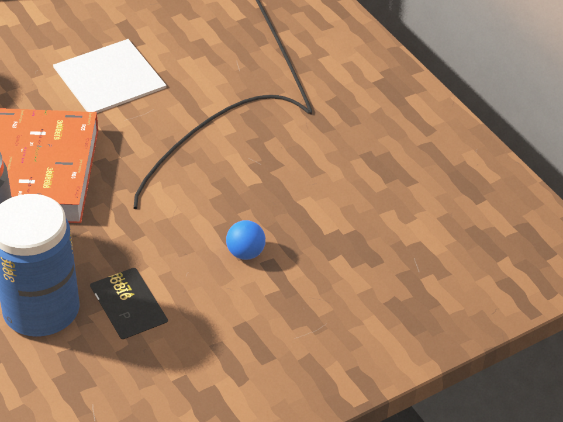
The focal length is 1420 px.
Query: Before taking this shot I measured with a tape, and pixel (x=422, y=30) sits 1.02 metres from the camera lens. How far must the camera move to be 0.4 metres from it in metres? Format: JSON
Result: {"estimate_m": 0.62}
